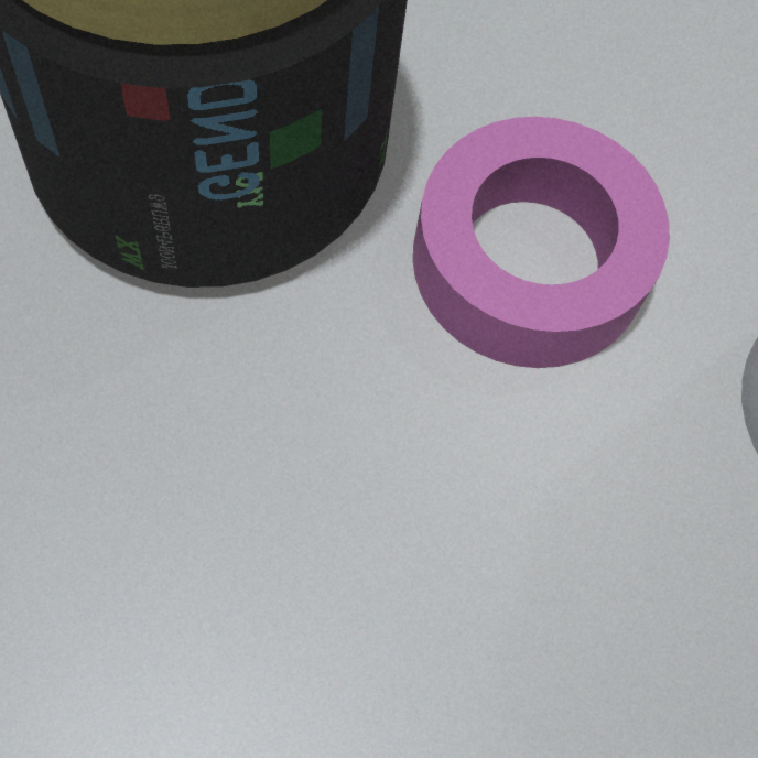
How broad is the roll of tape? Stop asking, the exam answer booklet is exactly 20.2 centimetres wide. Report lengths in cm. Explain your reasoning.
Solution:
Depth ≈ 25.9 cm
Edge pixels: (419, 212), (660, 272)
Span in pixels = sqrt((660 - 419)^2 + (272 - 212)^2) = 248 px
Focal length ≈ 1200 px
Real span = depth * span in pixels / focal length = 25.9 * 248 / 1200 = 5.4 cm
